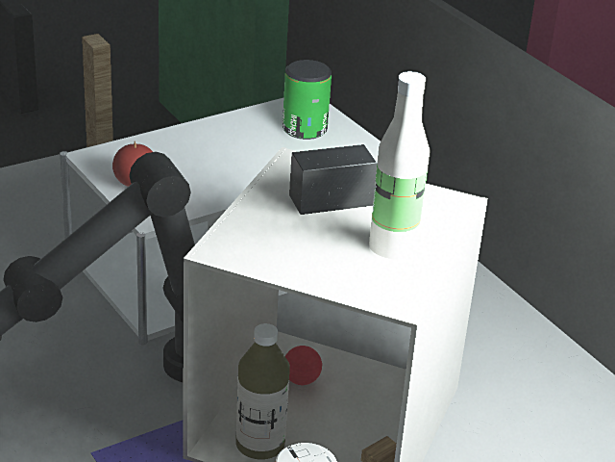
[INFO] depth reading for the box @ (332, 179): 1.6 m
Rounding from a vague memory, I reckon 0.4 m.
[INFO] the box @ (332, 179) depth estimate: 1.6 m
